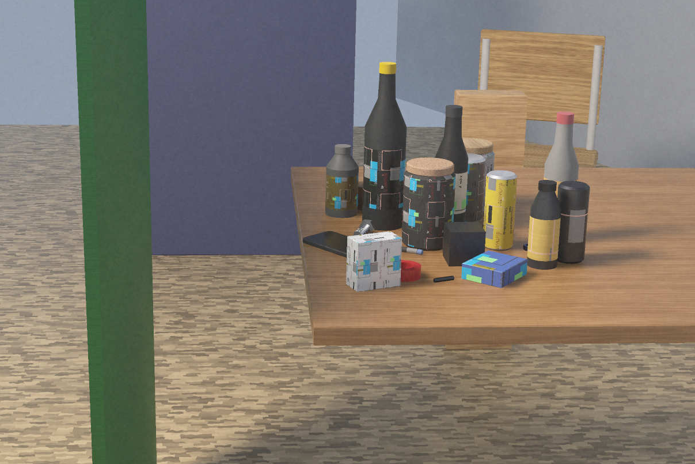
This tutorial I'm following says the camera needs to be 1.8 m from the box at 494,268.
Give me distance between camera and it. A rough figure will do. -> Depth: 2 m.
